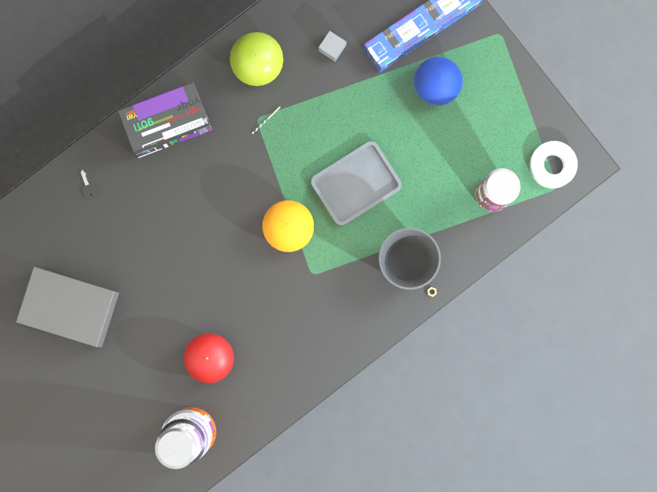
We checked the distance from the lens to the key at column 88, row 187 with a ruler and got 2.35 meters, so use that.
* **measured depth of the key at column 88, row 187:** 2.35 meters.
